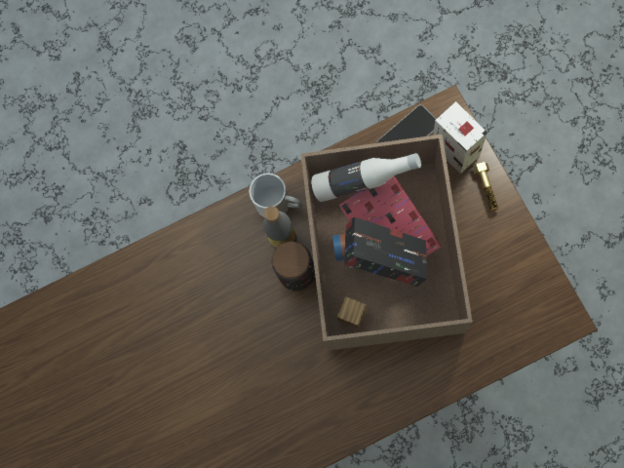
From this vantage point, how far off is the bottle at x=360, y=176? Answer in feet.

6.1 feet.

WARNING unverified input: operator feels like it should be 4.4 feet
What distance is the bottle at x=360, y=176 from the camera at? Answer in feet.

6.1 feet.

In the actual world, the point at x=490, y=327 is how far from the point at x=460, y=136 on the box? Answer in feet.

1.4 feet.

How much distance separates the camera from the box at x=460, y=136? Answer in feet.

6.2 feet.

